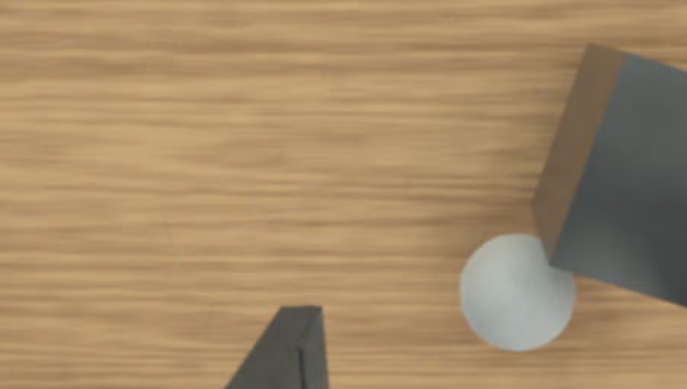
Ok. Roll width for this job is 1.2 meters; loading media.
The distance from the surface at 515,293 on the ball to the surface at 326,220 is 0.062 meters.
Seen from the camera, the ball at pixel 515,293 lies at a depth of 0.168 meters.
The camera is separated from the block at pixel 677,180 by 0.136 meters.
